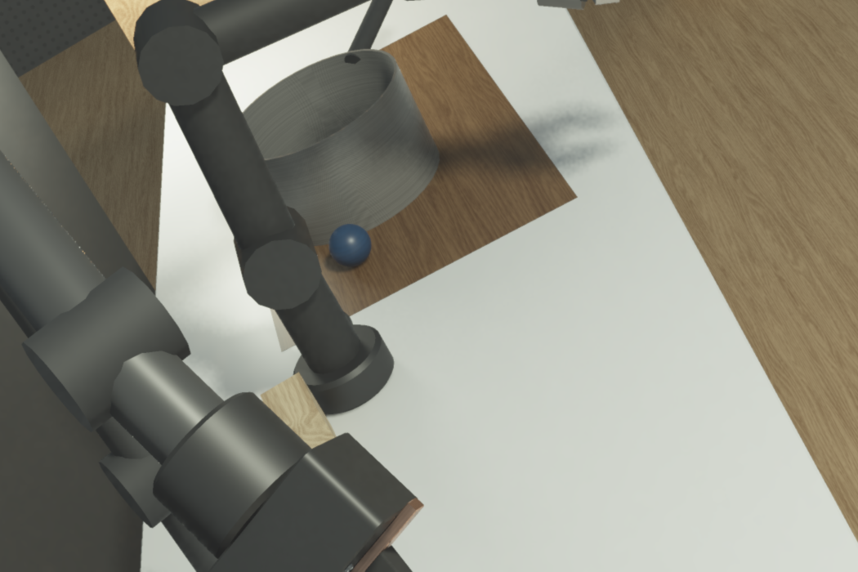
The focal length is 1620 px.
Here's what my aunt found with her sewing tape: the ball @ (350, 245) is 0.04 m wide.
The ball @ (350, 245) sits 1.52 m from the camera.
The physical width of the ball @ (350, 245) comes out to 0.04 m.
